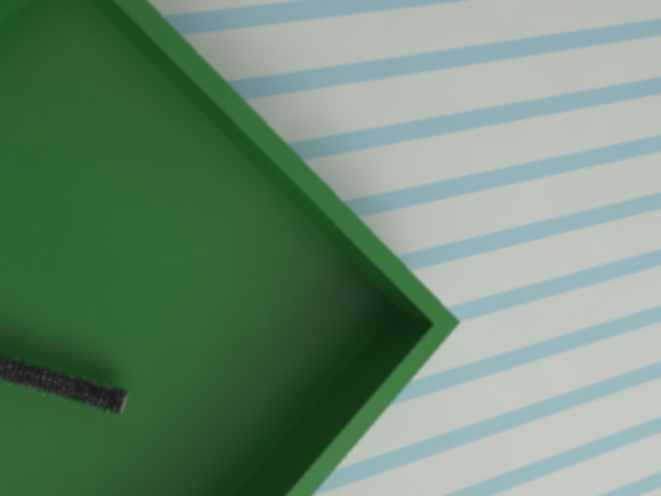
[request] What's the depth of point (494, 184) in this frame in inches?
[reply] 9.7 inches
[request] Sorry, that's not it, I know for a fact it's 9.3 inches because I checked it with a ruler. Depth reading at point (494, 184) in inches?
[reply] 9.3 inches
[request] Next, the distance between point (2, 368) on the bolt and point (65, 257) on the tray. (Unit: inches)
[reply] 1.3 inches
